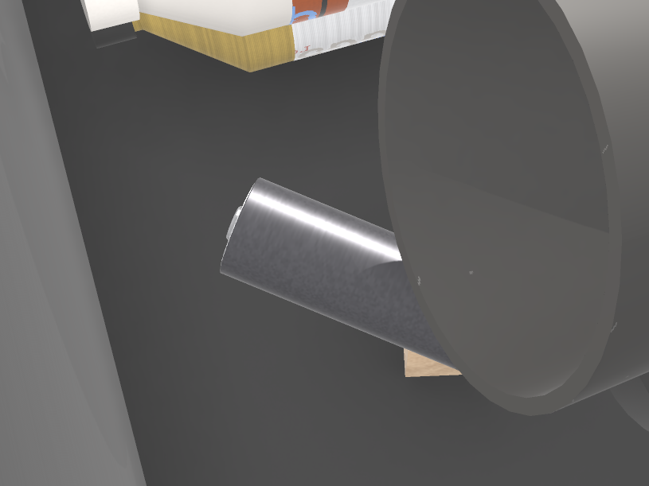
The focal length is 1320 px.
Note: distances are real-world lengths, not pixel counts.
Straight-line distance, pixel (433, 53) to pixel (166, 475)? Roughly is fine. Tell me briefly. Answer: approx 20 centimetres
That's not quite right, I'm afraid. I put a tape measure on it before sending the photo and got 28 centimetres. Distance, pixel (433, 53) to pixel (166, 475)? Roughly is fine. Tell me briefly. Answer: You said it's 28 centimetres.
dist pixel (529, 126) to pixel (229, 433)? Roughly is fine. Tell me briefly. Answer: It comes to 25 centimetres.
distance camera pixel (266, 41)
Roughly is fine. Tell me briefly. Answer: 56 centimetres.
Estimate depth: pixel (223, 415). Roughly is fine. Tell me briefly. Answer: 56 centimetres.
